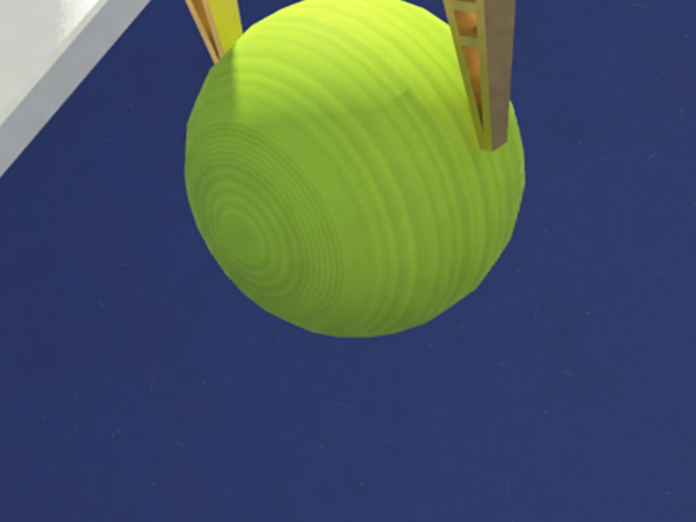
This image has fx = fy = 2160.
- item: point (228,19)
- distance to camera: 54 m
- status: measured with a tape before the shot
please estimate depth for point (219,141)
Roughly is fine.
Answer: 50cm
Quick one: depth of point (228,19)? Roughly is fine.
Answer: About 54cm, going by the photo. Is 54 m a typo?
